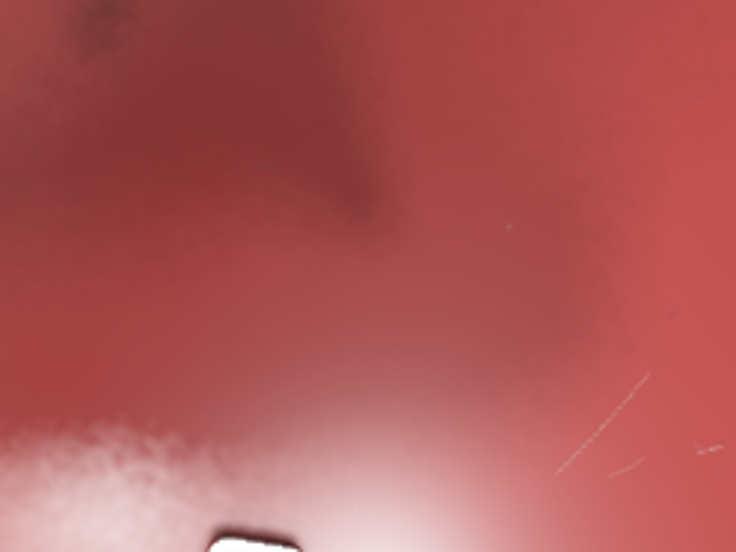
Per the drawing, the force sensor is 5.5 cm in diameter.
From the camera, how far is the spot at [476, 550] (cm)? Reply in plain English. 18.1 cm, roughly.
